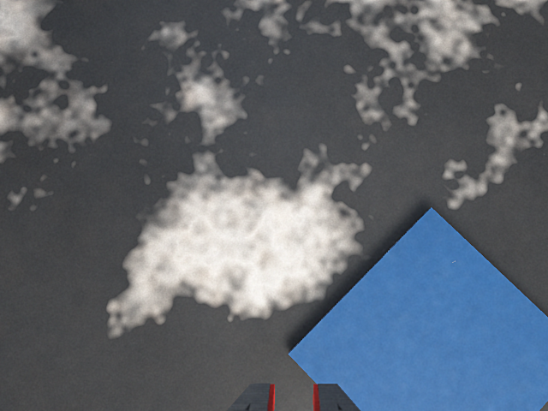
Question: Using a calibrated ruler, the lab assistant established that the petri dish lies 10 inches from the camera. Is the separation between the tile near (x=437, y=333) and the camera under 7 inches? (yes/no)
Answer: No

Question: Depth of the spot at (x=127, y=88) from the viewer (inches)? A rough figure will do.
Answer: 10

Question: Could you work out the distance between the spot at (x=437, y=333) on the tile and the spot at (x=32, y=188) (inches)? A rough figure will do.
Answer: 7

